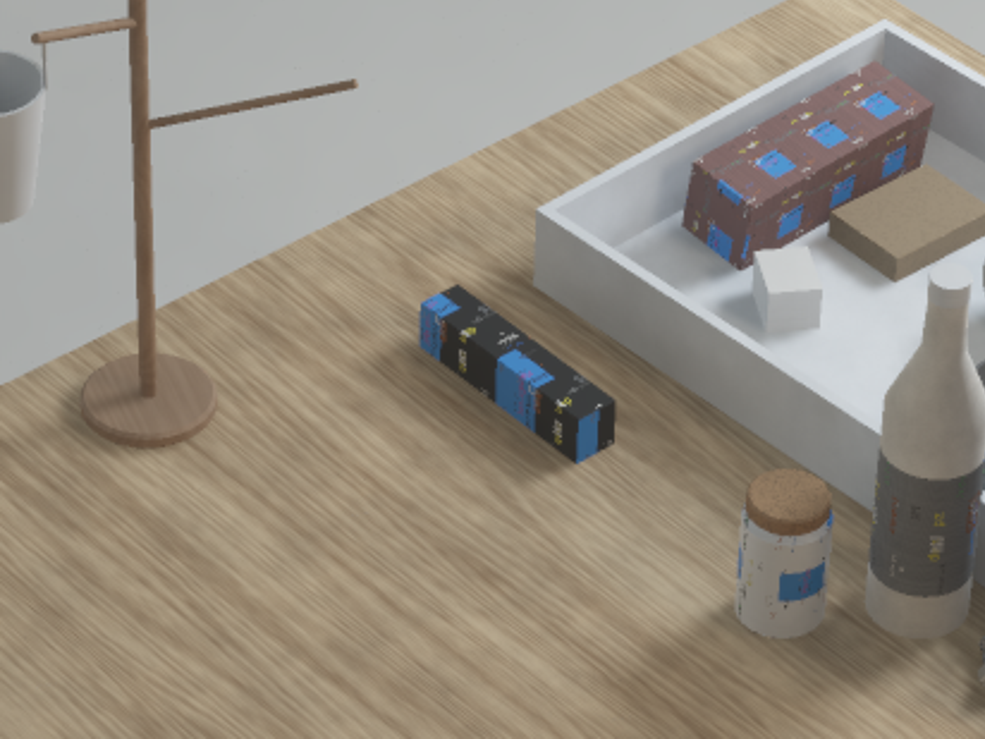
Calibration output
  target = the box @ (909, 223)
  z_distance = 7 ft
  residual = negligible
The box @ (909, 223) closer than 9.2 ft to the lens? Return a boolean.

True

